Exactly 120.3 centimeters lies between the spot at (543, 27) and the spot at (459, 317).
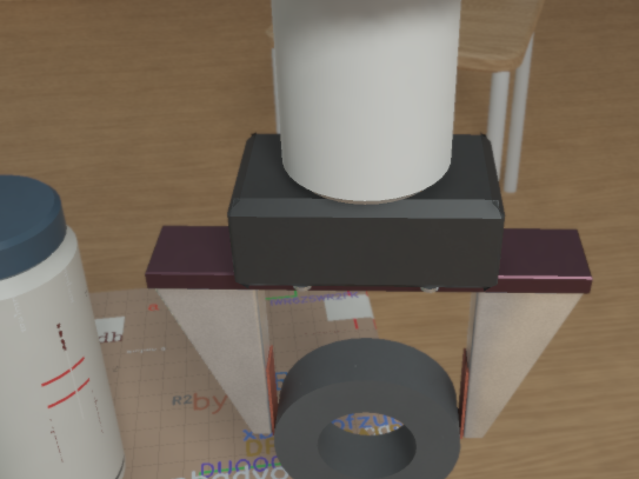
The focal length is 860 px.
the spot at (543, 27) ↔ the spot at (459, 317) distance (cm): 120.3
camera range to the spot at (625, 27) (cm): 212.7
